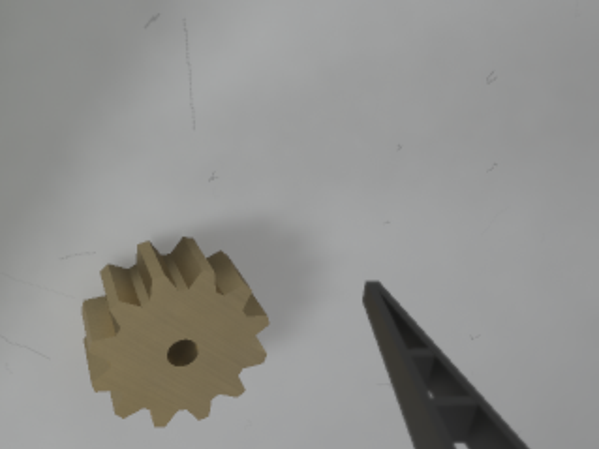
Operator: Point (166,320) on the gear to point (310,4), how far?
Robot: approx. 4 inches
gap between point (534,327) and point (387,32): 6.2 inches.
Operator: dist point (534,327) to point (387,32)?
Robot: 6.2 inches
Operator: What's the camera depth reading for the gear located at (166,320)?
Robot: approx. 6.7 inches
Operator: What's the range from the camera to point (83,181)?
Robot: approx. 6.5 inches
